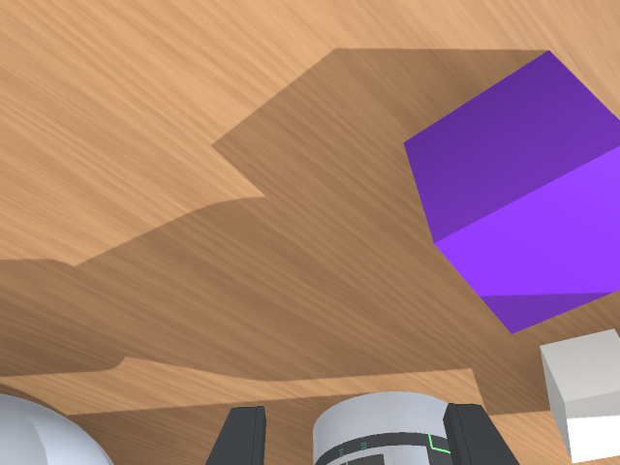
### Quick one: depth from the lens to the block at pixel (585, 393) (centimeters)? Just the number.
14.1

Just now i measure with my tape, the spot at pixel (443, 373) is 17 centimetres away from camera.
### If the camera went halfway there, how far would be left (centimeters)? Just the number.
8.5

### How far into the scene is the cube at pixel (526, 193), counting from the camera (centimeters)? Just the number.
7.7

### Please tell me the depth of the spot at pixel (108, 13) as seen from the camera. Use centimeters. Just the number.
8.9

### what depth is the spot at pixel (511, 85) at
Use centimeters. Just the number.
9.6

